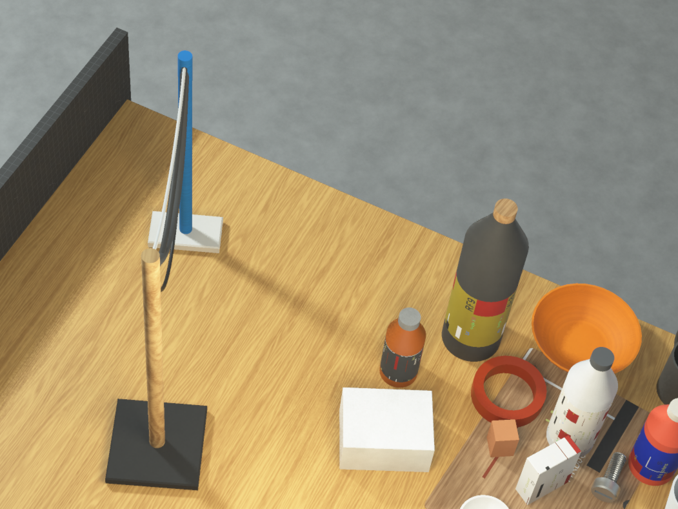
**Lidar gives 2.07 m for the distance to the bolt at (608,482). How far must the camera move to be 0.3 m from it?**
1.77 m

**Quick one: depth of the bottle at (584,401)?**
2.01 m

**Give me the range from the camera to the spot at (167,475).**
2.05 m

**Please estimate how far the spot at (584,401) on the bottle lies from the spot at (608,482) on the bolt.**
0.14 m

